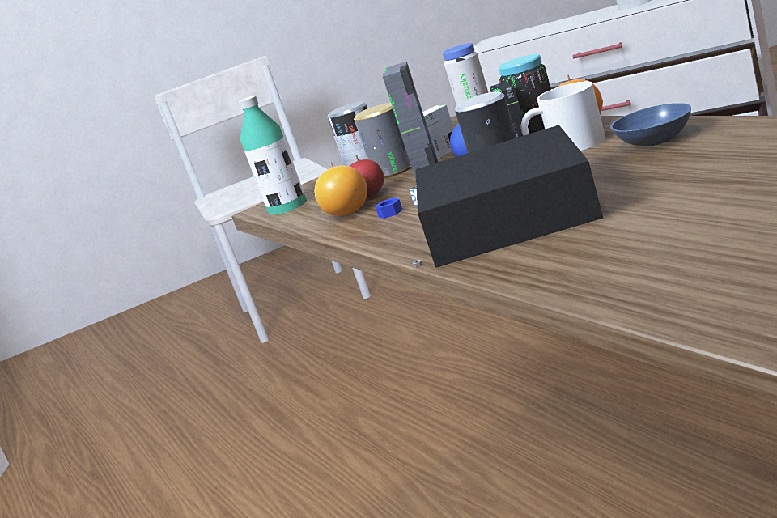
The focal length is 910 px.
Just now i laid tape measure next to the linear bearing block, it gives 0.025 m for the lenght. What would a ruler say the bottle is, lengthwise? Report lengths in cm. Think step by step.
Distance ≈ 150.3 cm
Edges: (247, 98), (288, 210)
Apparent span = √((288 − 247)² + (210 − 98)²) = 119 px
Actual span = distance × apparent span ÷ focal length = 150.3 × 119 ÷ 910 = 19.7 cm
